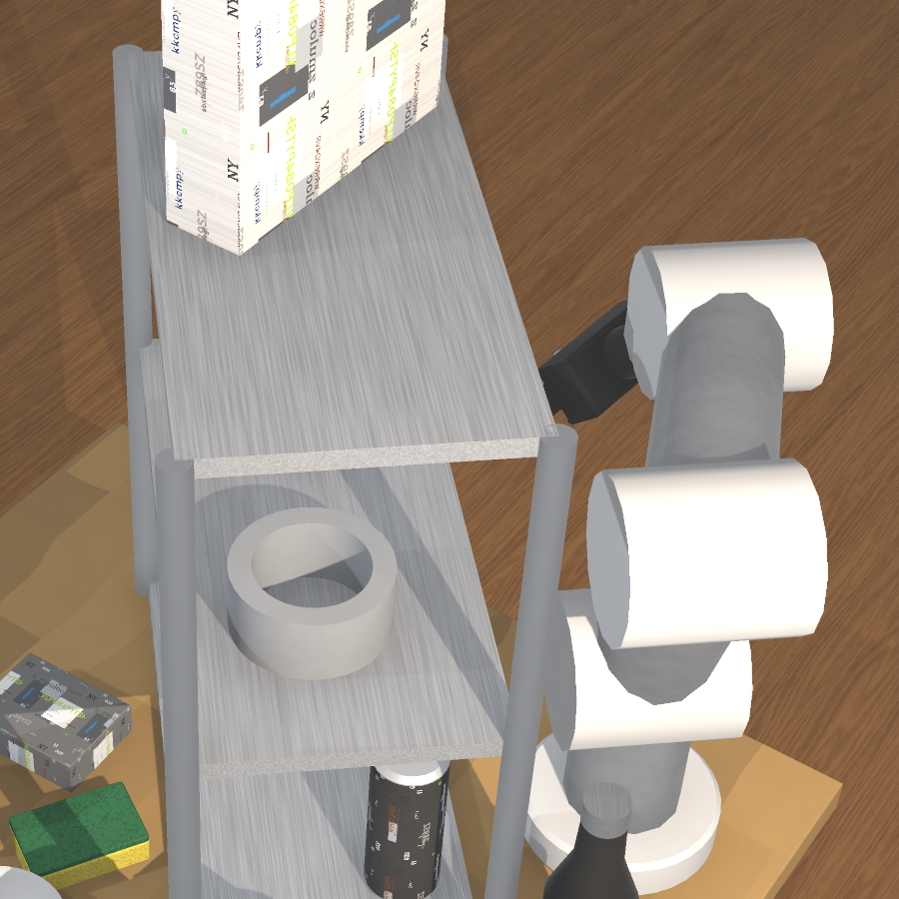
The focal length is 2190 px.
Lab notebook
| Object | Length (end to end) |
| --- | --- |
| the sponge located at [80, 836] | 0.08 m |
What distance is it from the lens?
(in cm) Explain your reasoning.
Physical size ≈ 8.0 cm (your figure)
Opposite edges: (19, 858), (140, 817)
Size in the image = √((140 - 19)² + (858 - 817)²) = 128 px
Distance from the camera = focal length · physical size / size in the image = 2190 · 8.0 / 128 = 136.9 cm
